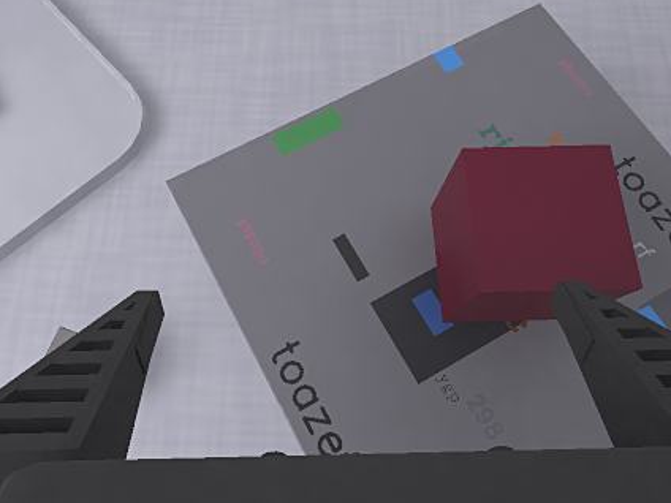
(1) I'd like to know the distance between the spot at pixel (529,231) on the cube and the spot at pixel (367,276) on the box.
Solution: 6.6 cm.
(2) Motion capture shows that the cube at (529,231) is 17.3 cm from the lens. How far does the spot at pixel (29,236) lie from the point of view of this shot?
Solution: 31.1 cm.
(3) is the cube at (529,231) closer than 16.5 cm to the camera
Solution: No.
